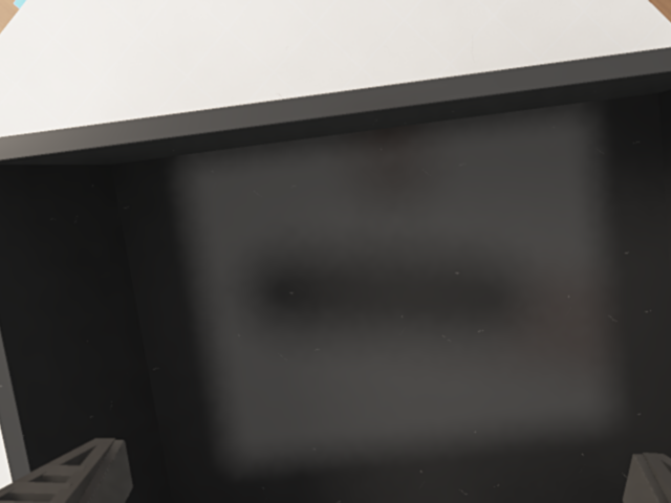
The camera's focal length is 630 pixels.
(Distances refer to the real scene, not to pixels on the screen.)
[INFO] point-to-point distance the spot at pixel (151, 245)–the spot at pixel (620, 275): 18 cm
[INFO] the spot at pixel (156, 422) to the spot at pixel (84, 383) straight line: 6 cm
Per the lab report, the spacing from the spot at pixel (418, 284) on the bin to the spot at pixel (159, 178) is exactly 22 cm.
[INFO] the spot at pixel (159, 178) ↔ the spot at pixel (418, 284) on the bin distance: 22 cm
